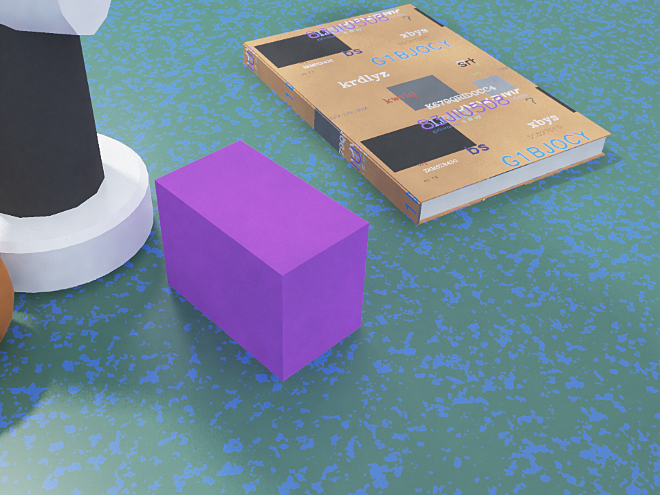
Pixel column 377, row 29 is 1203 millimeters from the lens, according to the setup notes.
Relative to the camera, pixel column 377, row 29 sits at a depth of 1203 millimeters.
